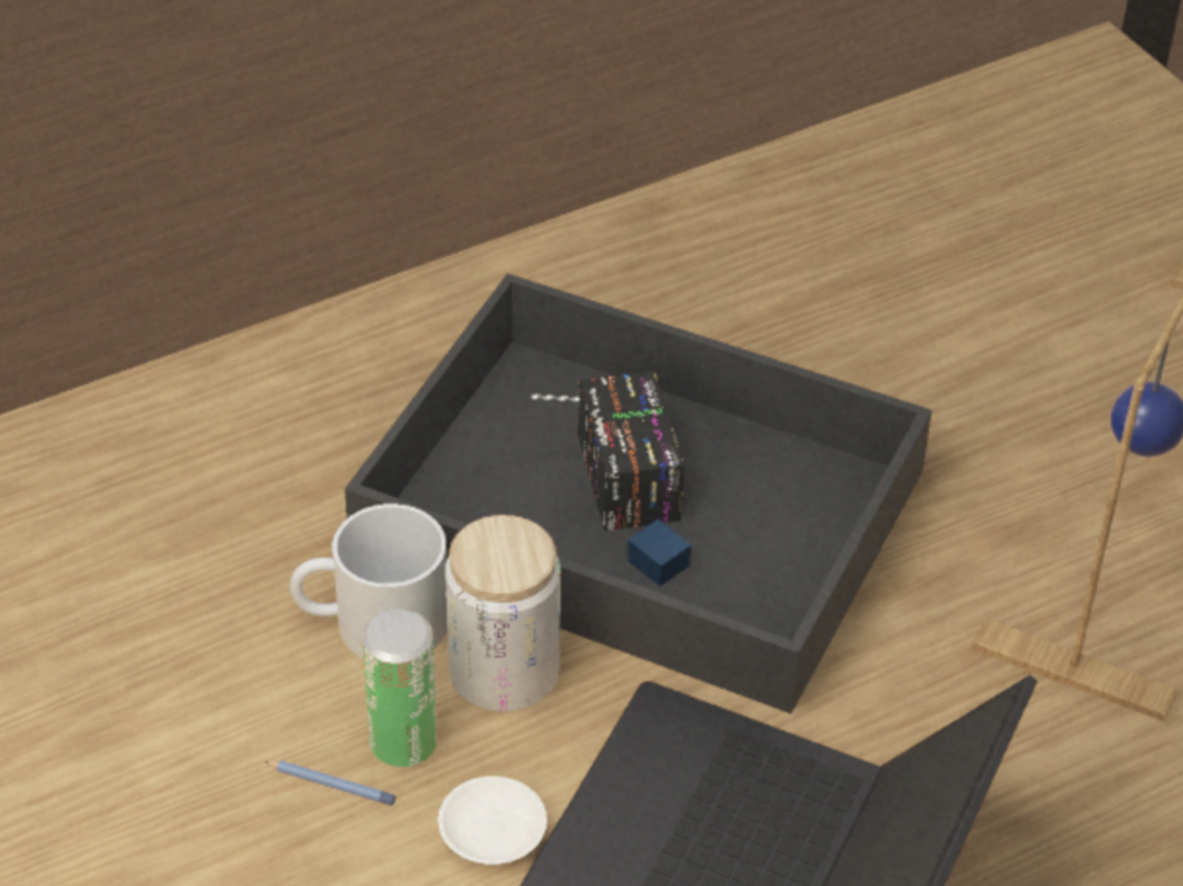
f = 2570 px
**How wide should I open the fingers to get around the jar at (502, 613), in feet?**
0.3 ft

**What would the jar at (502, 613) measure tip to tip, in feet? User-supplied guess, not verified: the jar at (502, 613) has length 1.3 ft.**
0.5 ft

